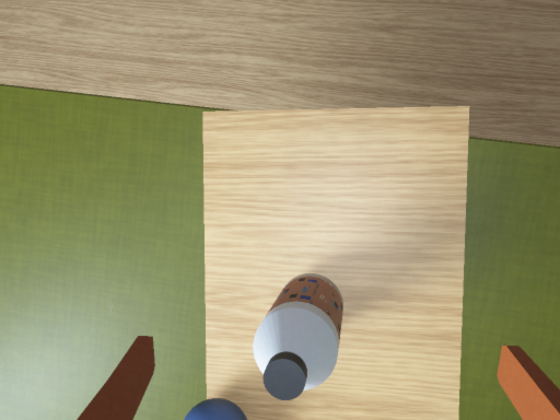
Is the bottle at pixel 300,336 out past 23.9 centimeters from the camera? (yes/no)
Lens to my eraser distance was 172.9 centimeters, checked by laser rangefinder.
Yes
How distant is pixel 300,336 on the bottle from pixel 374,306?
About 16.3 centimeters
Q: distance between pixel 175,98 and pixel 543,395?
About 124.8 centimeters
